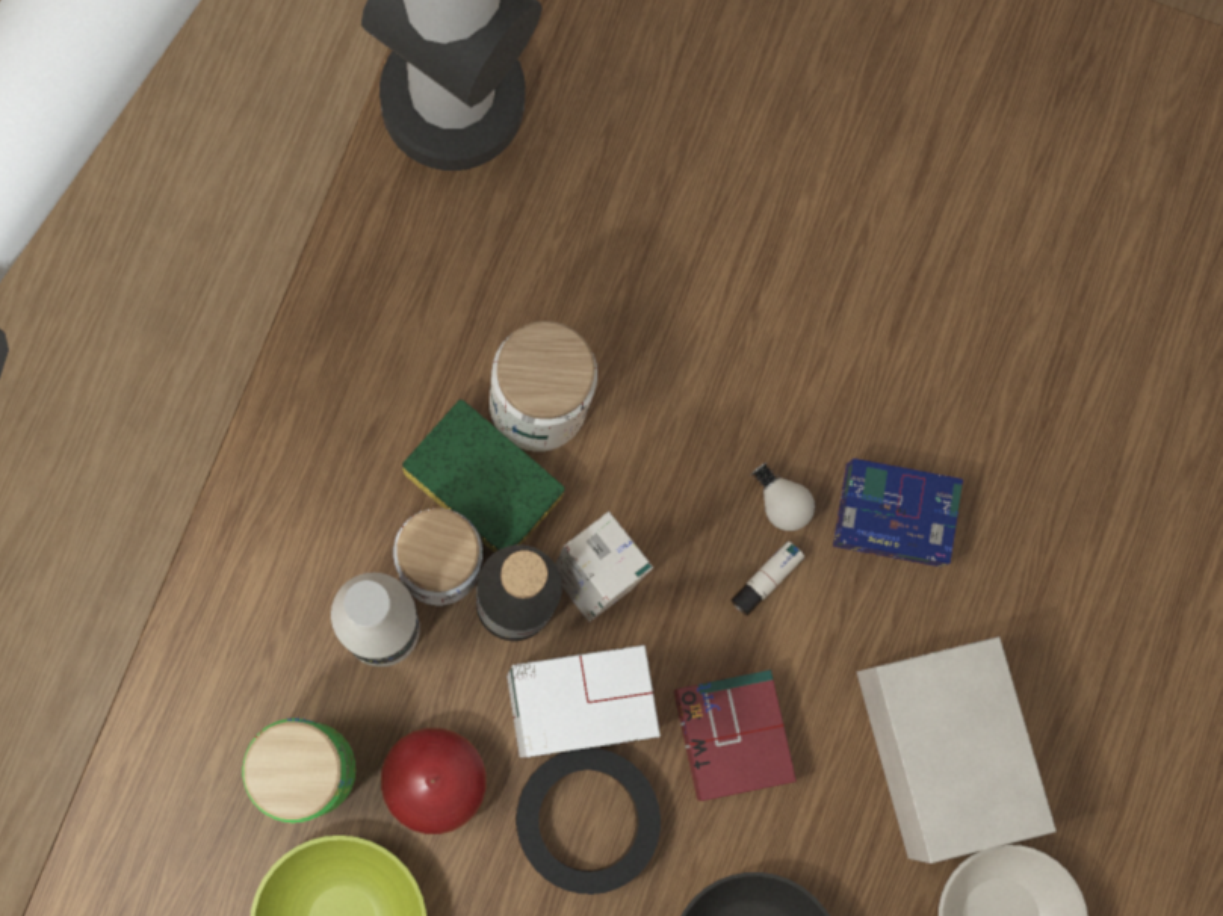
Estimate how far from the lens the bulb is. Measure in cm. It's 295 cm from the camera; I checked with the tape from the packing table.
295 centimetres

